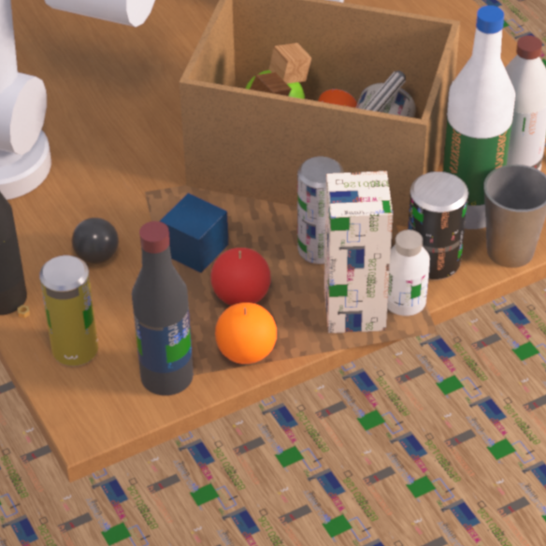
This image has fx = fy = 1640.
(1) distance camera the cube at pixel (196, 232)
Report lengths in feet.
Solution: ~6.4 feet
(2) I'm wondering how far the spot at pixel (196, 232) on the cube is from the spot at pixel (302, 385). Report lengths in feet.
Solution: ~3.8 feet
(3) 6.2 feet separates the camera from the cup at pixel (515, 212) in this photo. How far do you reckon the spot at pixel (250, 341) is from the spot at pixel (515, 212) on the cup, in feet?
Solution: ~1.1 feet
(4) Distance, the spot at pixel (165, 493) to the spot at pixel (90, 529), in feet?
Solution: ~0.5 feet
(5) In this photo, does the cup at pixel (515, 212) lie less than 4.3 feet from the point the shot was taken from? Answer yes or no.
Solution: no
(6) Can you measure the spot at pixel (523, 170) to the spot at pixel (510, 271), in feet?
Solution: ~0.4 feet
